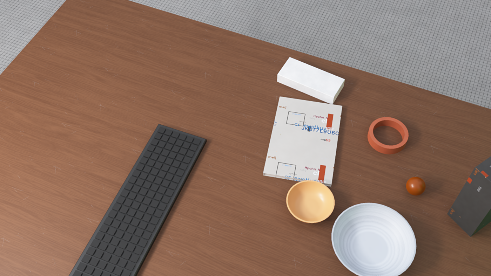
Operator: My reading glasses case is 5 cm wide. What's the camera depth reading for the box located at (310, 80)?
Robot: 149 cm
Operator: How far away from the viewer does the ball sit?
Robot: 129 cm
